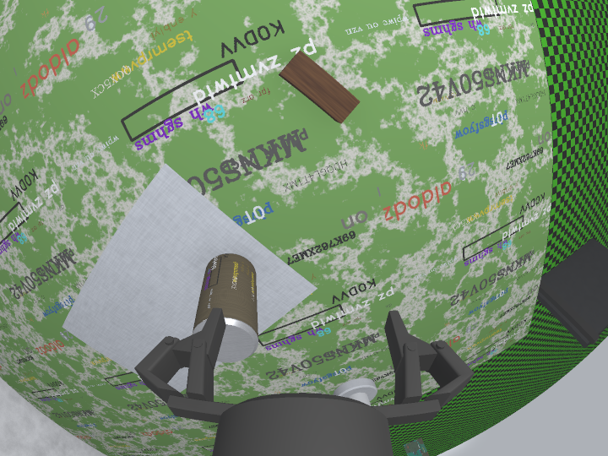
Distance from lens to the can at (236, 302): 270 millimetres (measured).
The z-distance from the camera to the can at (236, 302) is 270 millimetres.
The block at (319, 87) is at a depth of 259 millimetres.
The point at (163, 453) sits 606 millimetres from the camera.
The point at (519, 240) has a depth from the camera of 423 millimetres.
